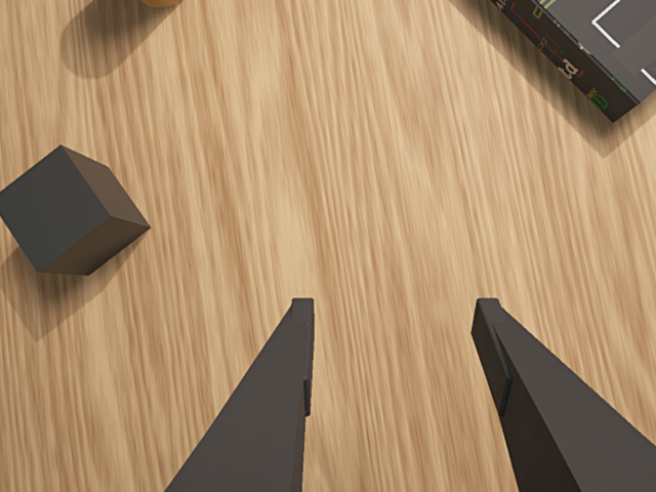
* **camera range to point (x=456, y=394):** 9.2 inches
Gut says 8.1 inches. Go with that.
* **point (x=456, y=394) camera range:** 9.2 inches
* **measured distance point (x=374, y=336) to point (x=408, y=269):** 1.4 inches
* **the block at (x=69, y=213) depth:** 8.6 inches
